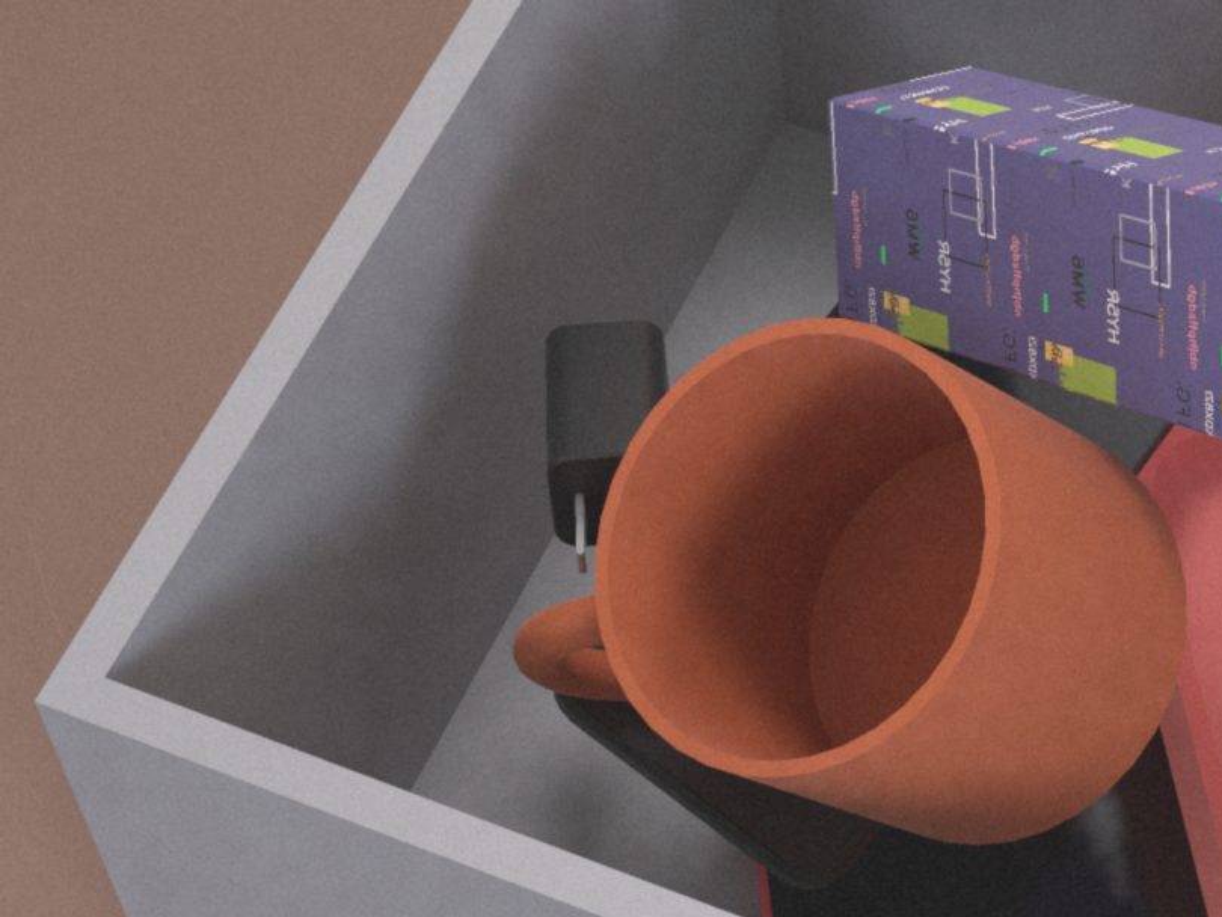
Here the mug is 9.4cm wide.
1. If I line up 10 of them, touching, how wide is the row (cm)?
94cm
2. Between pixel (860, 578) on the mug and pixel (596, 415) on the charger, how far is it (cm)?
About 5.1cm
